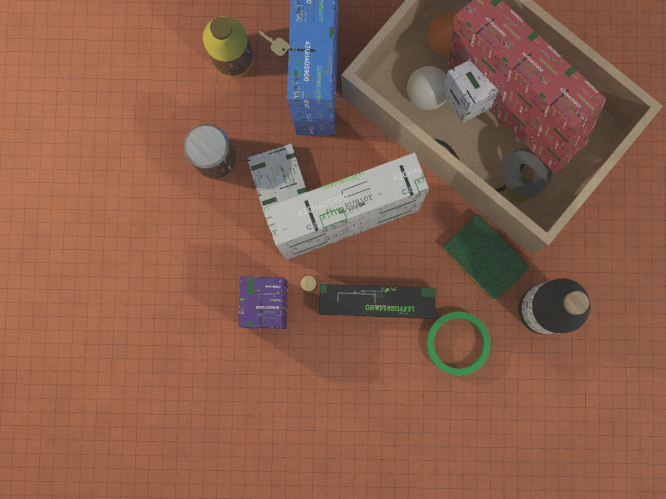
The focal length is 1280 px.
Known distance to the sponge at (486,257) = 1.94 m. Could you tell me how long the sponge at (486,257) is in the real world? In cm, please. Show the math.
Depth = 194.0 cm (from the question)
Edge pixels: (459, 230), (512, 284)
Size in the image = sqrt((512 - 459)^2 + (284 - 230)^2) = 76 px
Physical size = depth * size in the image / focal length = 194.0 * 76 / 1280 = 11.5 cm
